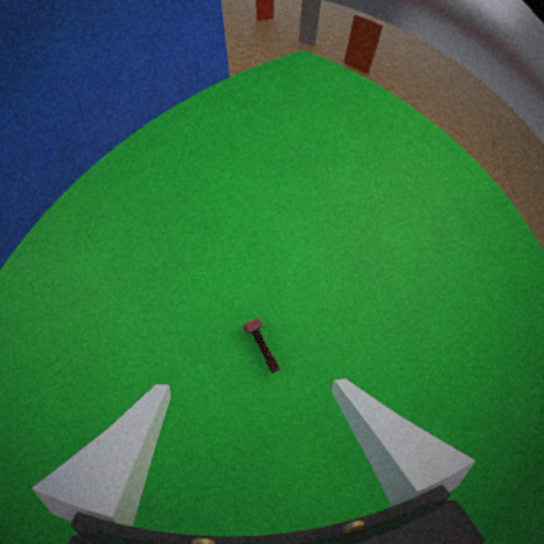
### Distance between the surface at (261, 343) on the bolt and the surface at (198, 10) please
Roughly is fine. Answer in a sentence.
The Euclidean distance from the surface at (261, 343) on the bolt to the surface at (198, 10) measures 0.63 m.

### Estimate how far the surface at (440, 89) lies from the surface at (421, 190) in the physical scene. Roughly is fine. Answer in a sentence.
The straight-line distance between the surface at (421, 190) and the surface at (440, 89) is 2.45 m.

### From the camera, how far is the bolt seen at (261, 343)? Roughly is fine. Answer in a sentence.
The range from the camera to the bolt seen at (261, 343) is 0.18 m.

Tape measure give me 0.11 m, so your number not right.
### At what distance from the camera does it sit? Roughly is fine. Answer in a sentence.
Relative to the camera, the bolt seen at (261, 343) sits at a depth of 0.11 m.

